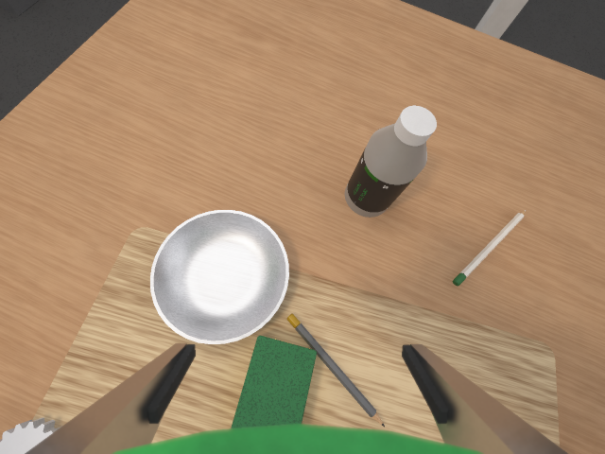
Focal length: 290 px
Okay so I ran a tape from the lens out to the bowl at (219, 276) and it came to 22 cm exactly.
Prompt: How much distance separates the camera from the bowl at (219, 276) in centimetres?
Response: 22 cm.

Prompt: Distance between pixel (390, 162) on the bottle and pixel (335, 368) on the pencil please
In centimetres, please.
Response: 14.4 cm.

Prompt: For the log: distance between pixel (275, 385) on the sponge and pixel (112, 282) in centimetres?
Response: 13.8 cm.

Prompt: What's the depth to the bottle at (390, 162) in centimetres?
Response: 18.6 cm.

